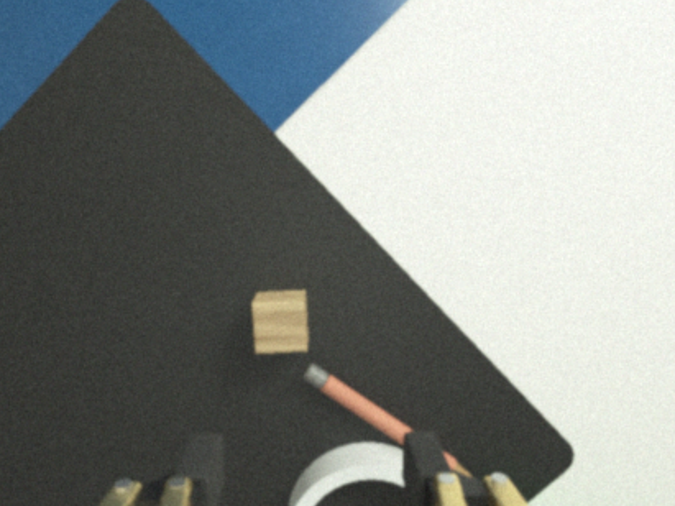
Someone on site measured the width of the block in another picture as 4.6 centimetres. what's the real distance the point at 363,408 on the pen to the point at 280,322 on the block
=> Looks like 7.2 centimetres.
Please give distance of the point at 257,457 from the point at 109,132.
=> 19.7 centimetres or so.
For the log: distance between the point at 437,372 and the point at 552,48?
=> They're about 18.2 centimetres apart.
